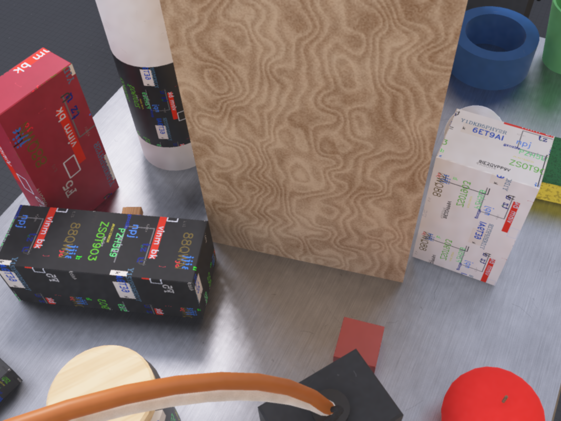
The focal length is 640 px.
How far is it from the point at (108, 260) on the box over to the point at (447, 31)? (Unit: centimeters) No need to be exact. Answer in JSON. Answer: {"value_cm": 36}
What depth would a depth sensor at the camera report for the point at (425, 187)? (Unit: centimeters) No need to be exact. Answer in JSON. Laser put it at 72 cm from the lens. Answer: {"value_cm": 72}
